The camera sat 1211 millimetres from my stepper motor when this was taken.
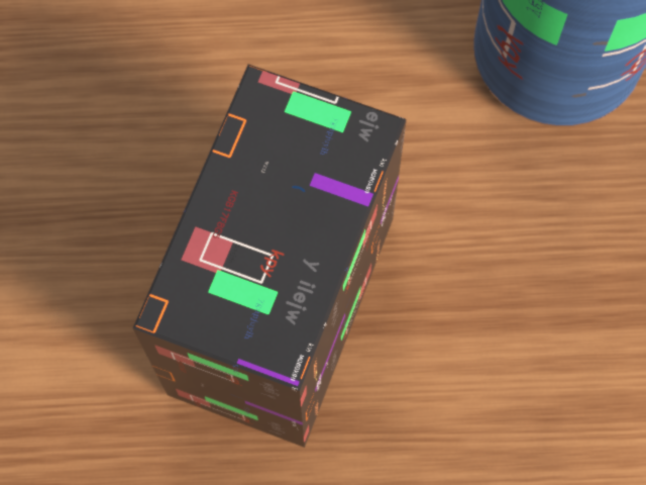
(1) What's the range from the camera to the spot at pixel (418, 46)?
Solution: 445 millimetres.
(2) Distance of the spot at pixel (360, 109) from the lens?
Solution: 353 millimetres.
